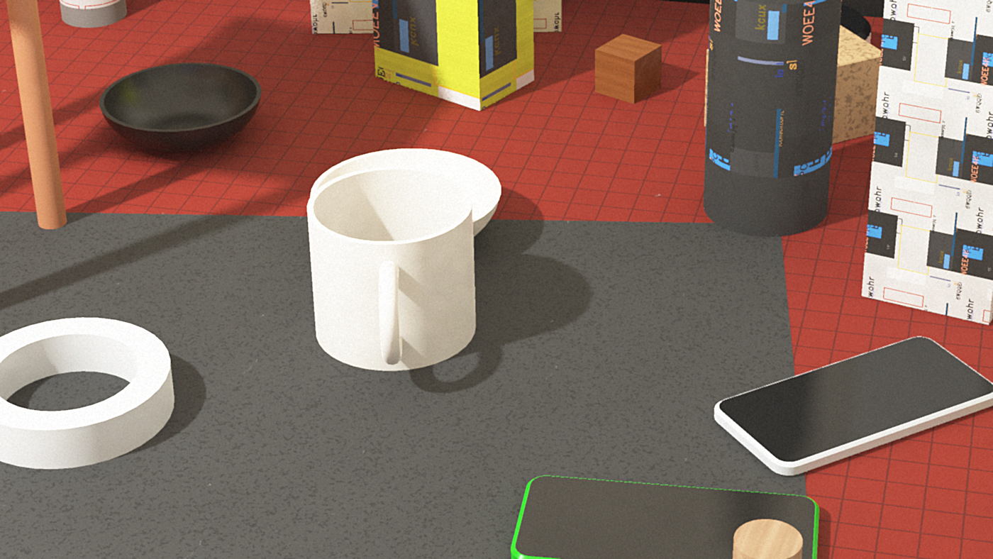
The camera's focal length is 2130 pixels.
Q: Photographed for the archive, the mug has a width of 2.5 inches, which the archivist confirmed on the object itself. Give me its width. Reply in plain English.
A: 2.5 inches
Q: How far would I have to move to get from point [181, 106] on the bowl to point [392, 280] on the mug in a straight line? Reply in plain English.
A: Straight line: 11 inches.
